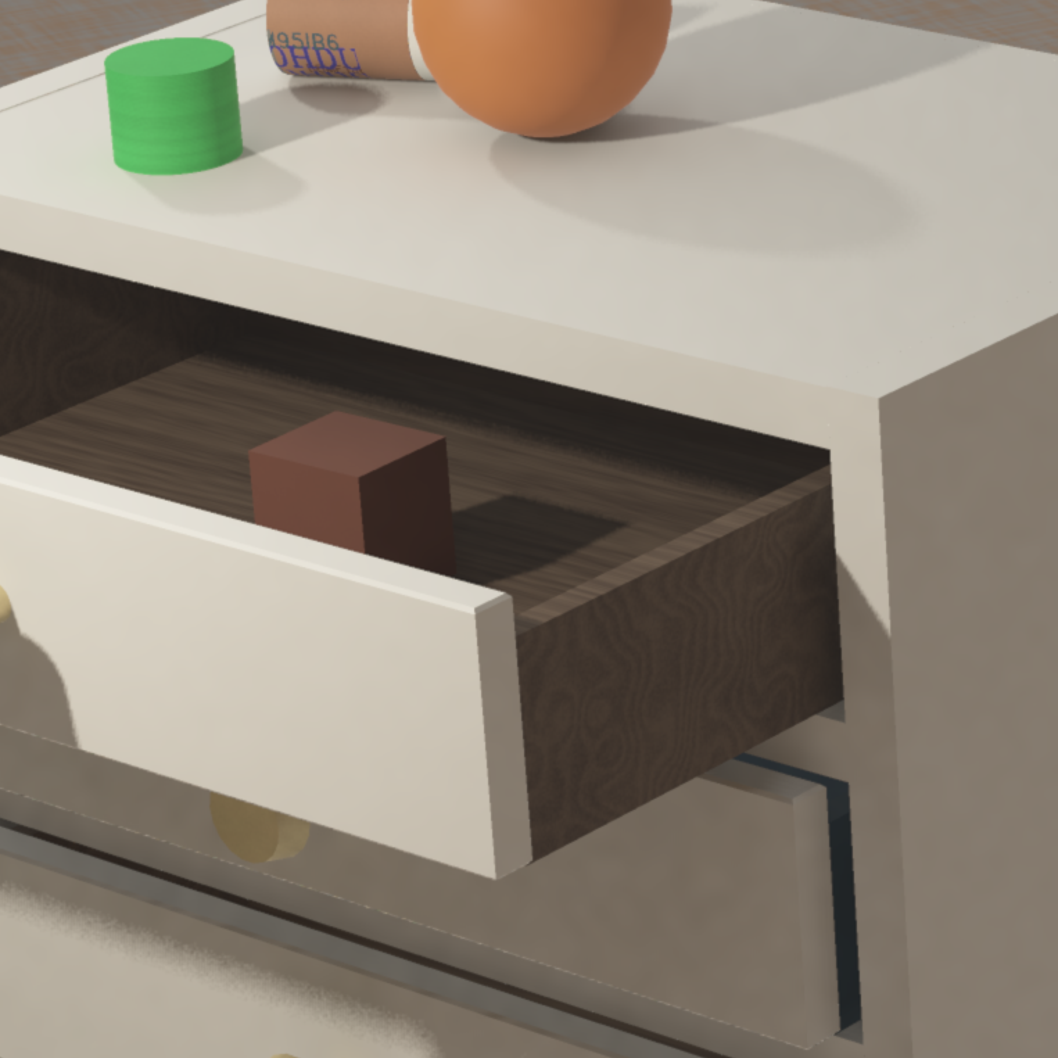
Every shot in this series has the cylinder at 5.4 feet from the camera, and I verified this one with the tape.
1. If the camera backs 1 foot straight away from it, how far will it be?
6.4 feet
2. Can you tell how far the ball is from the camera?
~5.3 feet
